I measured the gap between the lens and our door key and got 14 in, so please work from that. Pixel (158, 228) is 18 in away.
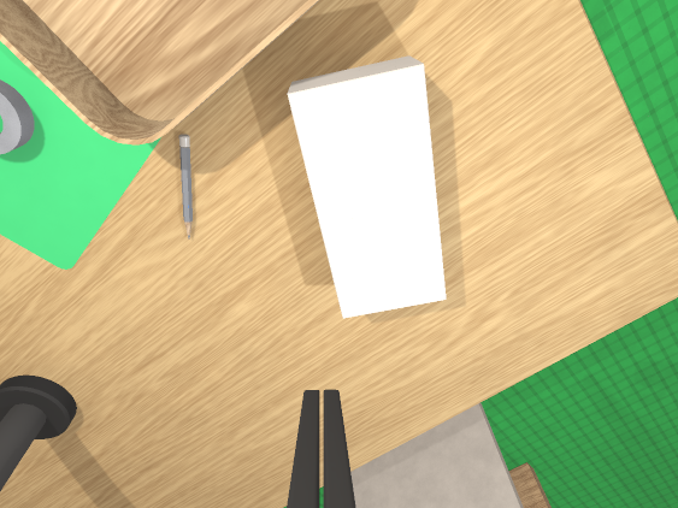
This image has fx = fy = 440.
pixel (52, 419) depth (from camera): 22 in
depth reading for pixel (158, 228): 18 in
